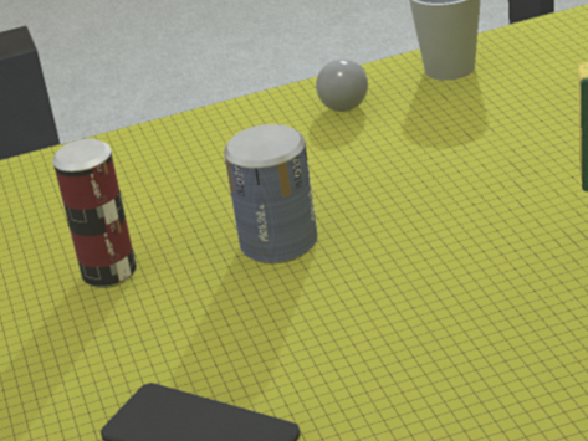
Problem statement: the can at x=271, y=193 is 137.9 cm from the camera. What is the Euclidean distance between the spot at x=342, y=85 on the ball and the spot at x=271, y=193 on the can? about 31.5 cm
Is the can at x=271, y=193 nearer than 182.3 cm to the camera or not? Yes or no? yes
